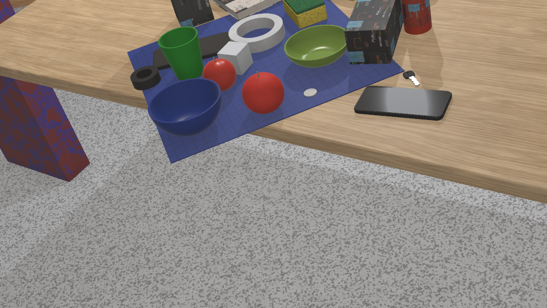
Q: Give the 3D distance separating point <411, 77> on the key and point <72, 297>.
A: 1.373 m
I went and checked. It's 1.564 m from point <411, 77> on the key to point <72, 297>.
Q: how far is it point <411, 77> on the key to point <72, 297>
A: 1.564 m
